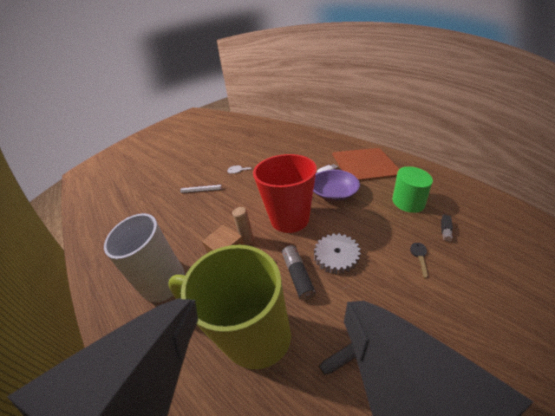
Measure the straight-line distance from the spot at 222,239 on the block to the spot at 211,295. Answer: ~9.5 centimeters
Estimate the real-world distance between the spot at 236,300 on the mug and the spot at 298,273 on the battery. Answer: They're about 7.1 centimeters apart.
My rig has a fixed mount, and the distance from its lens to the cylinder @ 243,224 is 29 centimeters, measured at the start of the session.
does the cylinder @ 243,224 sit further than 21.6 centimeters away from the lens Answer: Yes
